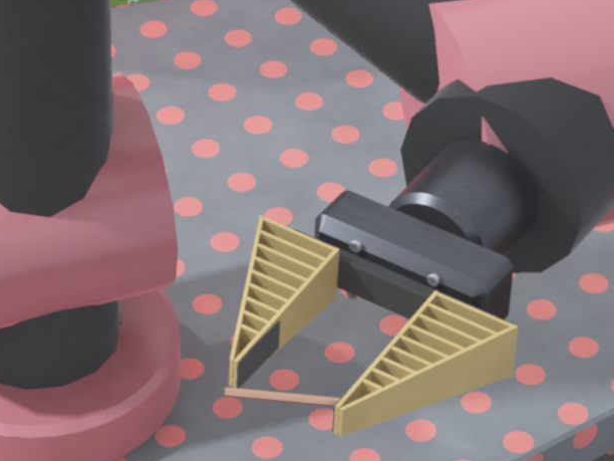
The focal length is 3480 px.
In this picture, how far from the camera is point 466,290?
1.29 metres.
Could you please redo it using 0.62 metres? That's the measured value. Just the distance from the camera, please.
0.62 metres.
